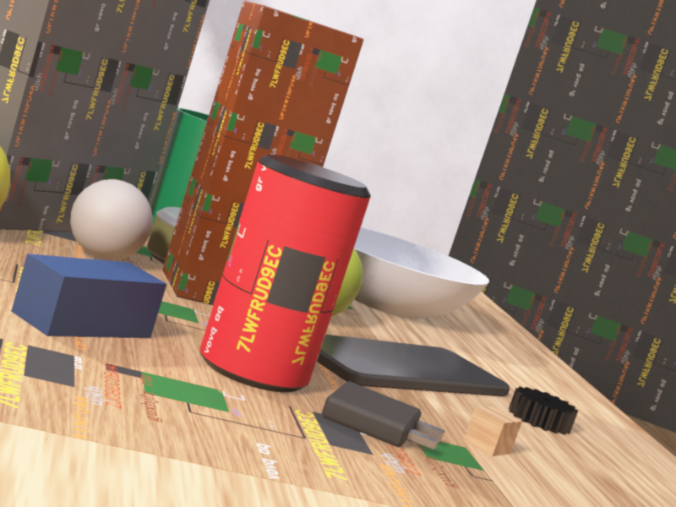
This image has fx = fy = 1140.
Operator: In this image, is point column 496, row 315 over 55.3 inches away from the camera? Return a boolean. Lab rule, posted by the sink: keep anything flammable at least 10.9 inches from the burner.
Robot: False.
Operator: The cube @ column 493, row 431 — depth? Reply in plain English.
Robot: About 25.5 inches from the camera.
